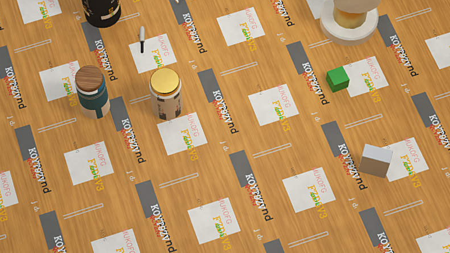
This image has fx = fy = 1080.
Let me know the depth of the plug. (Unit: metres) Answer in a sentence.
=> That's 2.56 meters.
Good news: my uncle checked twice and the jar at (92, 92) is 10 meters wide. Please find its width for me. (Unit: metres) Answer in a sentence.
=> Roughly 0.06 meters. The 10 meters figure must have the wrong number or unit.
